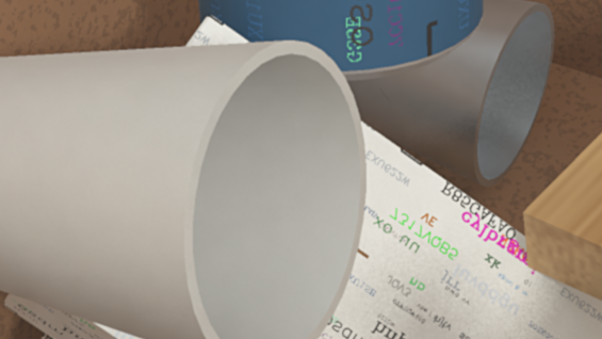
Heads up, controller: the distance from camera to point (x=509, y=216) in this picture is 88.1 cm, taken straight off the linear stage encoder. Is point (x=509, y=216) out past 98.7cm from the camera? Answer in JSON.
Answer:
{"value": false}
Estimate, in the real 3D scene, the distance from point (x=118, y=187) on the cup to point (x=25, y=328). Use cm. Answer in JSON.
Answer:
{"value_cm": 33.5}
